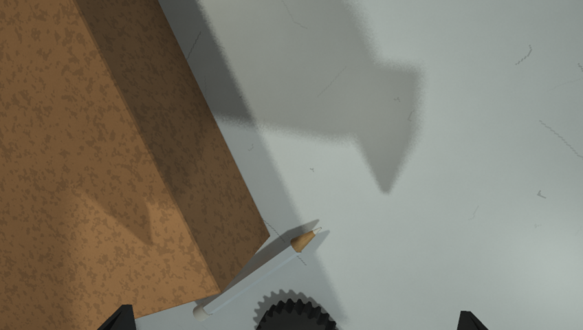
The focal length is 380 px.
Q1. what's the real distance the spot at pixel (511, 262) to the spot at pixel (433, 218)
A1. roughly 1.6 inches

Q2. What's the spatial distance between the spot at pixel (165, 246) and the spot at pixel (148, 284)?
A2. roughly 0.9 inches

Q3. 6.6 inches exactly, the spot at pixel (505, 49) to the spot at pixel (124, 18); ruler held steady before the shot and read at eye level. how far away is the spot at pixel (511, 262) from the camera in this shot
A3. roughly 7.2 inches

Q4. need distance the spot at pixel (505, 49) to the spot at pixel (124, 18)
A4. 6.6 inches

